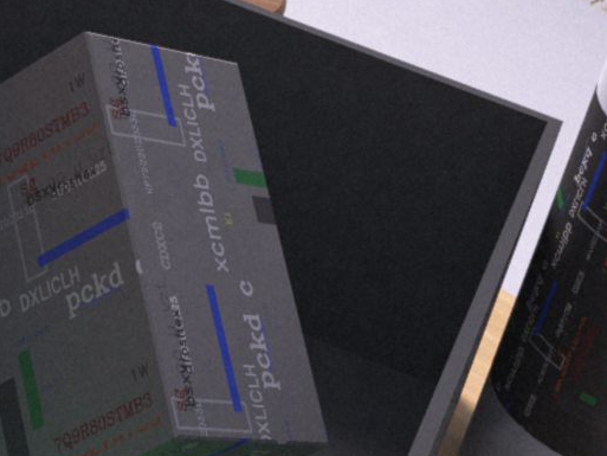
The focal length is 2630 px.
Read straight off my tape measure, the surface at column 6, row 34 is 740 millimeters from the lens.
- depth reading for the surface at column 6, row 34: 740 millimeters
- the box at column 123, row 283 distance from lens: 574 millimeters
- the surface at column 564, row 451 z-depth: 687 millimeters
